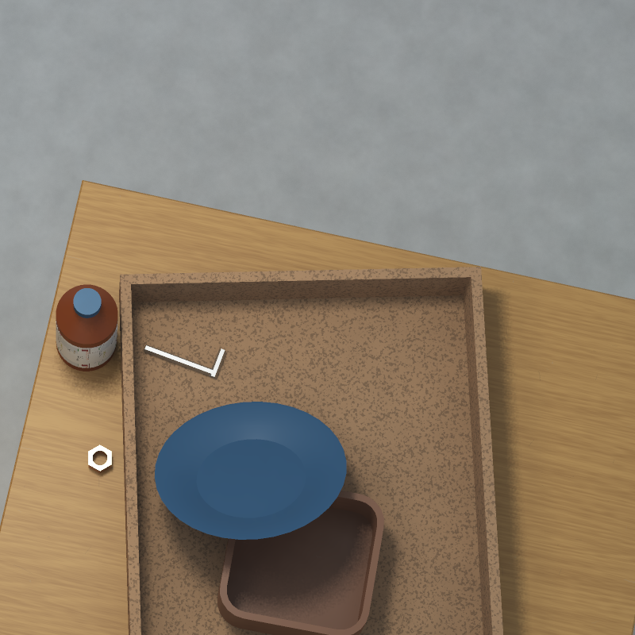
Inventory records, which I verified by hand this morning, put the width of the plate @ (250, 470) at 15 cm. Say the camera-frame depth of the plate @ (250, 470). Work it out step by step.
True size ≈ 15.0 cm (as stated)
Edges: (155, 470), (345, 470)
Apparent size = 345 - 155 = 190 px
Focal length ≈ 3170 px
Depth = focal length × true size / apparent size = 3170 × 15.0 / 190 = 250.3 cm
